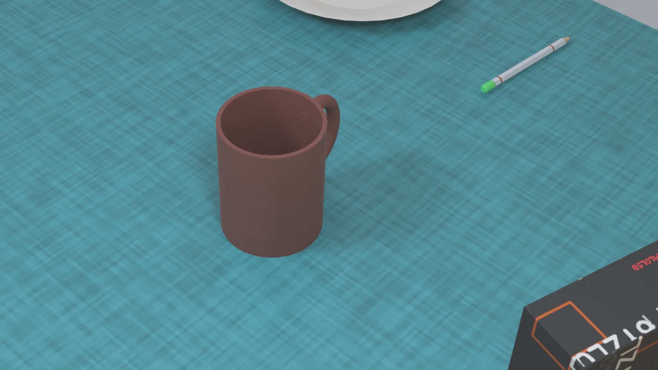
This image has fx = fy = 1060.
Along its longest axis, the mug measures 11.7 cm.
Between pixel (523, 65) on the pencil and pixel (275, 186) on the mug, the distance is 30.5 cm.
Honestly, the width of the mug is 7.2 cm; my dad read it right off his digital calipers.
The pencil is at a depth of 88.8 cm.
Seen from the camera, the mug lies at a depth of 68.2 cm.
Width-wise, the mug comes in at 7.2 cm.
